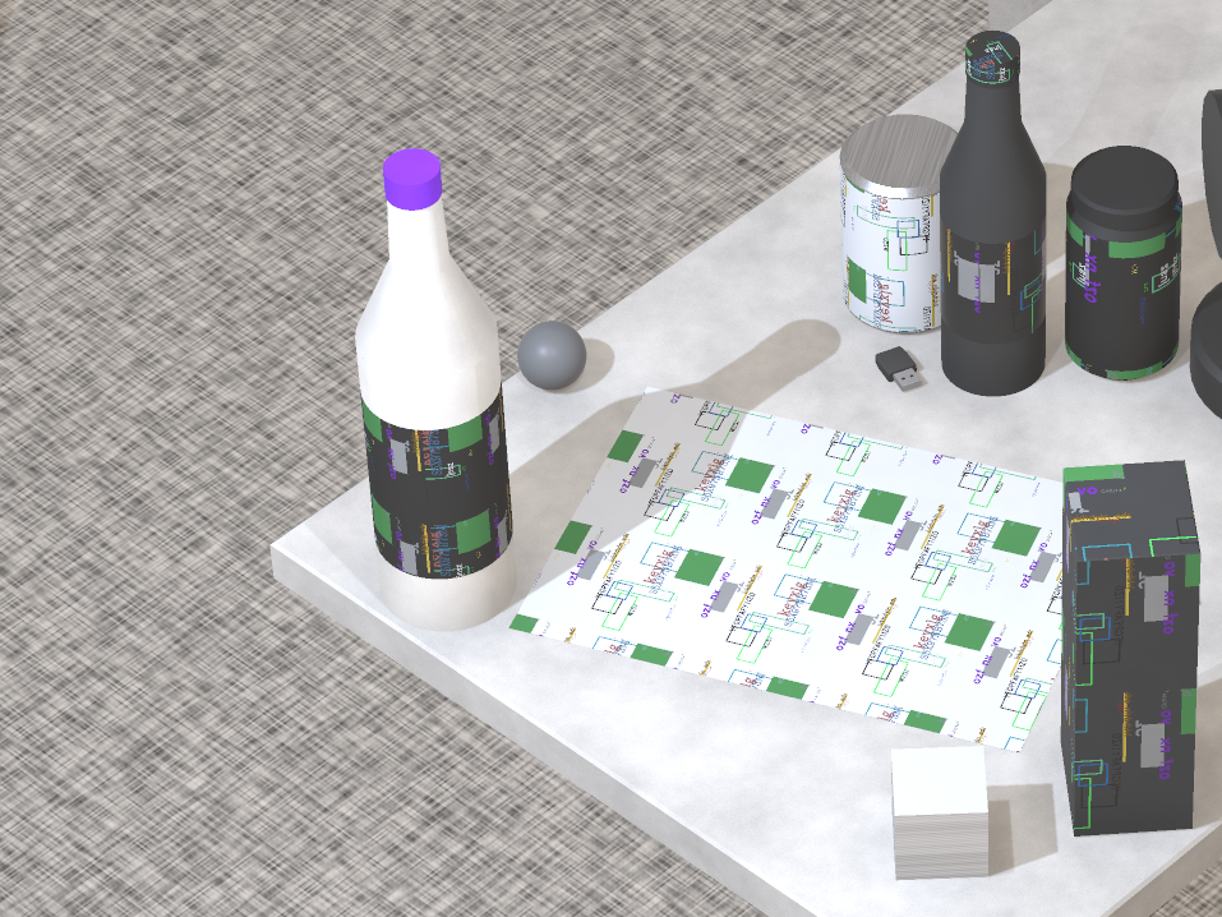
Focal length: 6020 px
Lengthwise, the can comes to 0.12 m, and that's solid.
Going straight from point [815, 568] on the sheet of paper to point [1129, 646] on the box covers 0.29 m.
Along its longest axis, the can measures 0.12 m.
